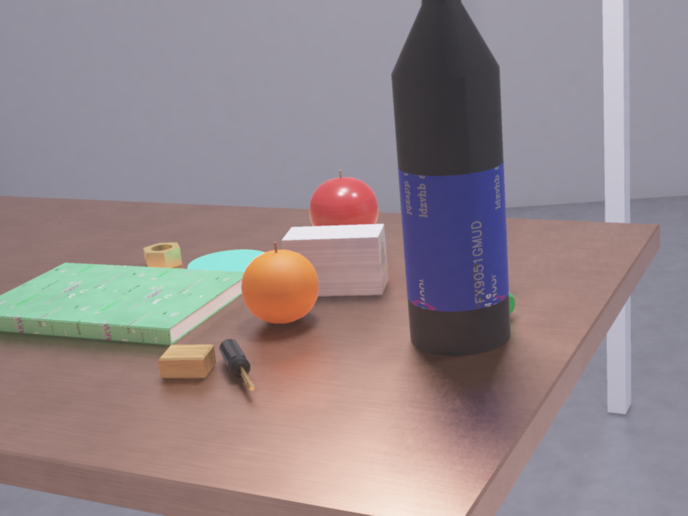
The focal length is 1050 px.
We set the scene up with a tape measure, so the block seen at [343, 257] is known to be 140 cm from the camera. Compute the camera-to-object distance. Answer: 140 cm
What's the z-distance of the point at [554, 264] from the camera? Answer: 146.5 cm
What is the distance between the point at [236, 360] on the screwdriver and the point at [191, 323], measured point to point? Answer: 19 cm
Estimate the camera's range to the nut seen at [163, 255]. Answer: 159.3 cm
